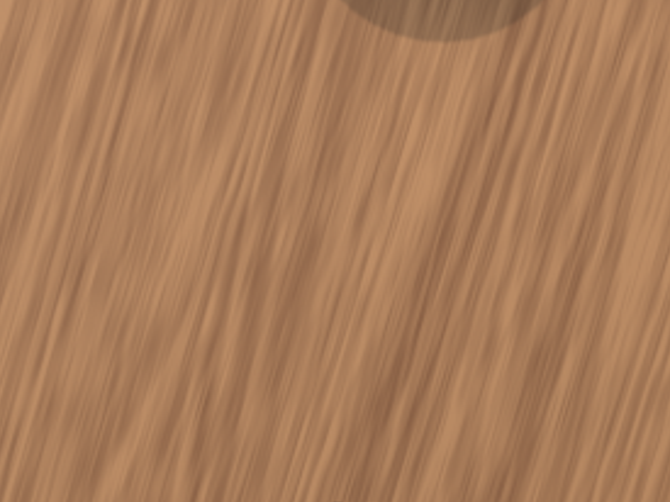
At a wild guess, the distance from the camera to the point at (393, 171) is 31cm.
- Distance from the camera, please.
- ~24.2cm
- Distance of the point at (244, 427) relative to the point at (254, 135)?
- ~8.8cm
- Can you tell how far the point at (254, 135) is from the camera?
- ~24.3cm
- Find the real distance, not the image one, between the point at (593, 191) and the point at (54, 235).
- ~16.2cm
